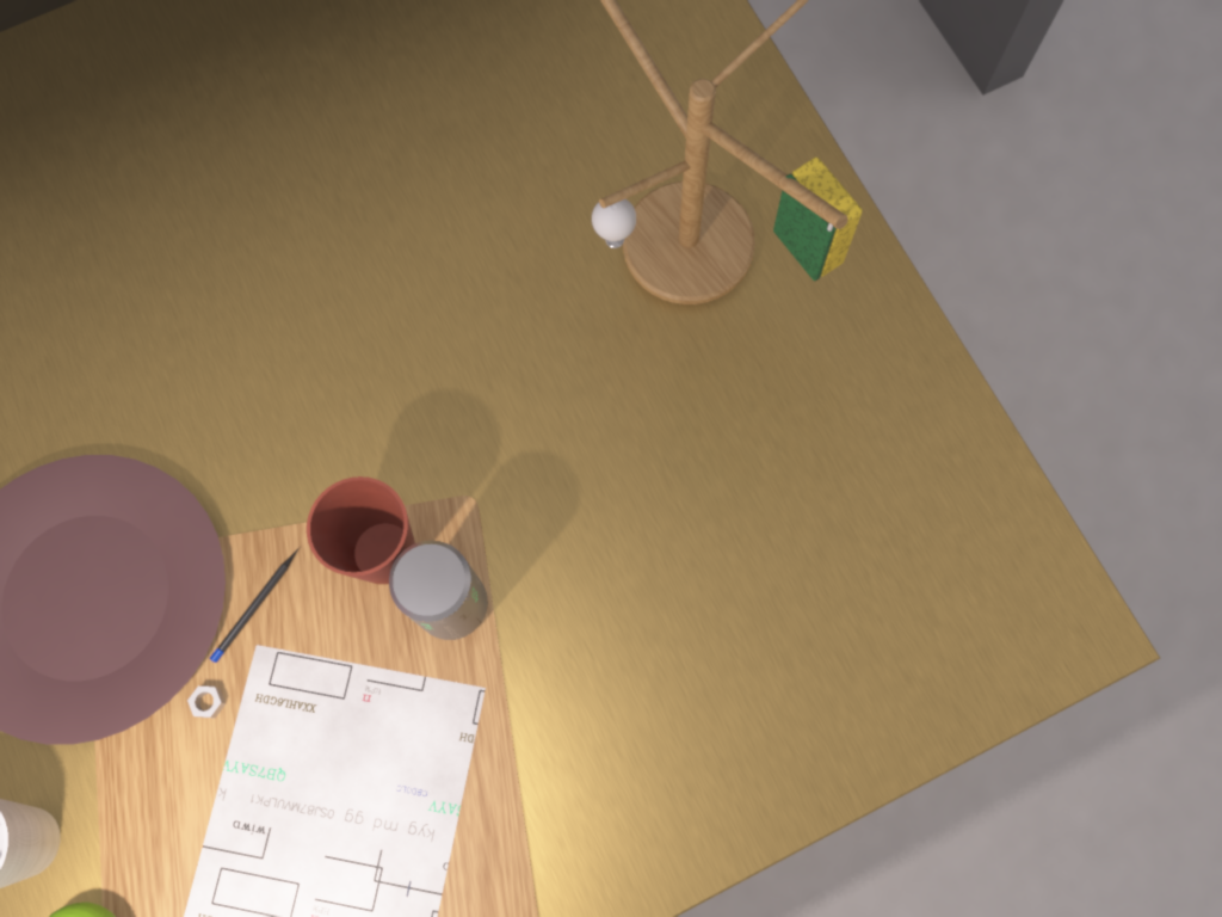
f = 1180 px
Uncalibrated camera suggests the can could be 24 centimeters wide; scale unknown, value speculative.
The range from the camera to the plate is 106 centimeters.
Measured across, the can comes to 6 centimeters.
